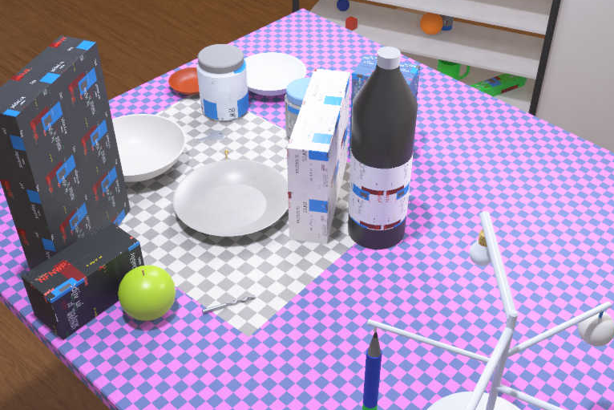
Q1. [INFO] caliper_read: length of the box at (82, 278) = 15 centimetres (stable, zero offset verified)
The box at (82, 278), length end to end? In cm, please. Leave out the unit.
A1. 15

